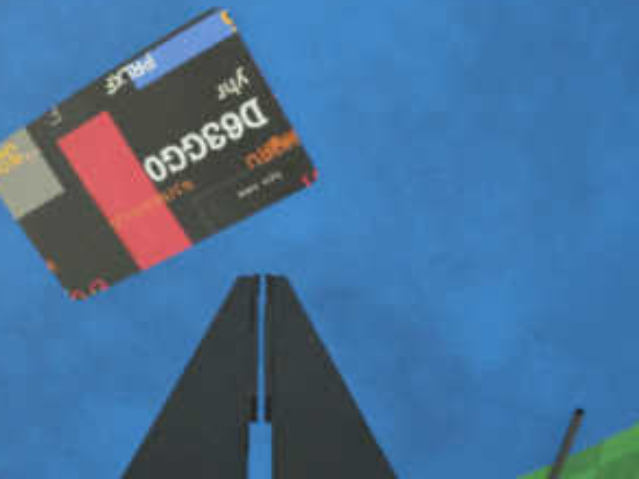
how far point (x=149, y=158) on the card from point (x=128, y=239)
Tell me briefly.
It's about 2.6 cm.

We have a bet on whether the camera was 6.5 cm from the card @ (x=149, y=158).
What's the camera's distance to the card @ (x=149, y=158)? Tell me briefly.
13.9 cm, roughly.

